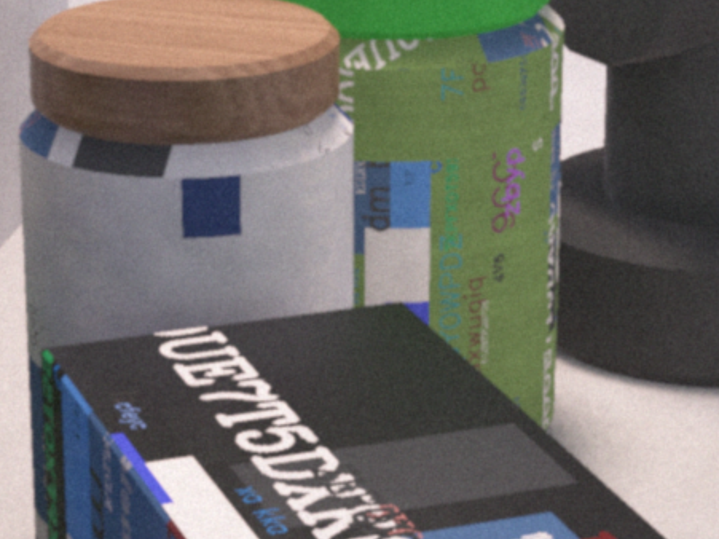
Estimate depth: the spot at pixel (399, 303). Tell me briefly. In camera coordinates, the spot at pixel (399, 303) has a depth of 51.9 centimeters.
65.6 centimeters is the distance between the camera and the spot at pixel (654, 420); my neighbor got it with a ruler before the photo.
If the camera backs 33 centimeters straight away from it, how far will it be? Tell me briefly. Going by the figure you gave, it's 98.6 centimeters.
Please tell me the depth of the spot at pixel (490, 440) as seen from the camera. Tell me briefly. The distance from the camera to the spot at pixel (490, 440) is 45.9 centimeters.
